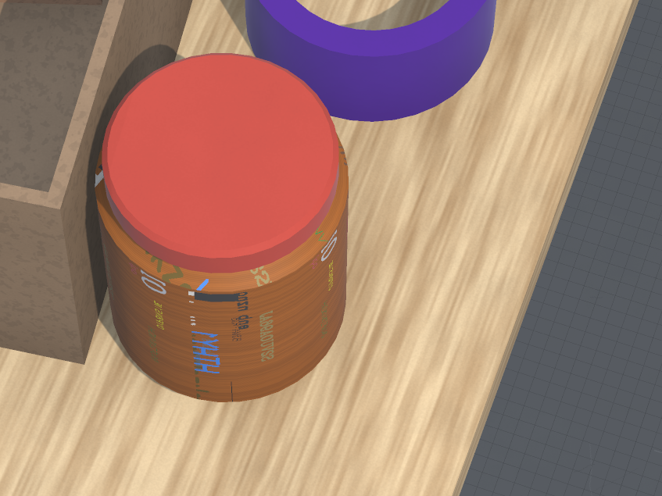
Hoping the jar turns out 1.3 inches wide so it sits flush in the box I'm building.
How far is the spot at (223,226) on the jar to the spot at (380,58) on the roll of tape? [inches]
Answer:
5.5 inches.
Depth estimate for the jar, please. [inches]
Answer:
38.3 inches.
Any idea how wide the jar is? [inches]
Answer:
3.4 inches.
